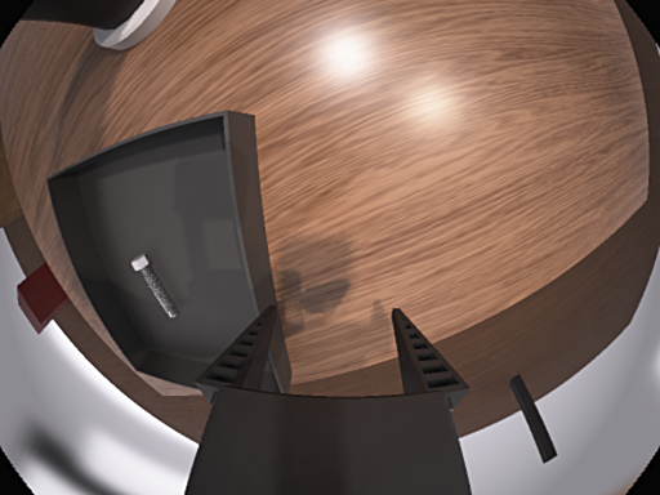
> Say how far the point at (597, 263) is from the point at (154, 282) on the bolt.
265.8 cm
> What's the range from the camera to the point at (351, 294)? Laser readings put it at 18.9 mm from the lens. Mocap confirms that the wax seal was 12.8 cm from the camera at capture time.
It looks closer to 18.9 cm, so I'd double-check that 18.9 mm.
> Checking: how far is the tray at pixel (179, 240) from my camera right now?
16.7 cm
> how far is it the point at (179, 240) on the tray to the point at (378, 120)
17.1 cm
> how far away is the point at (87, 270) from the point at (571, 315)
291.1 cm
